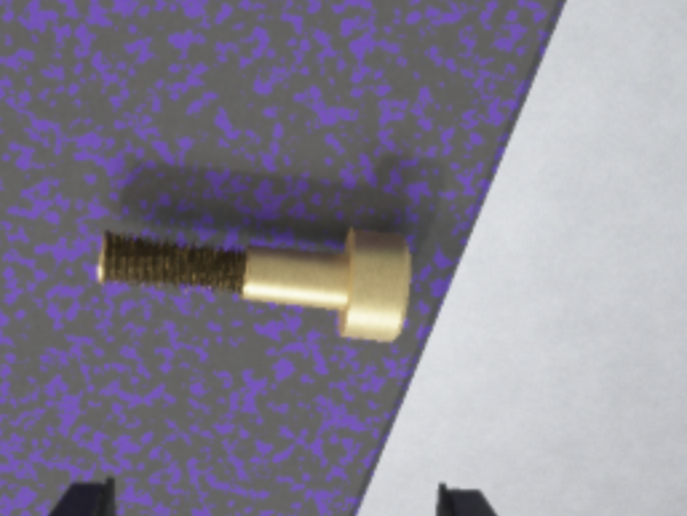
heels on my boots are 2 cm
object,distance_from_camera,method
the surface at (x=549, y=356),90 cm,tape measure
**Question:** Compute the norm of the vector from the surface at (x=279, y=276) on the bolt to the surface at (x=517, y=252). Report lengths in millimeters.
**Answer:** 755

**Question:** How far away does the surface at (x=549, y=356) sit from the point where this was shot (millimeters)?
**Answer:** 900

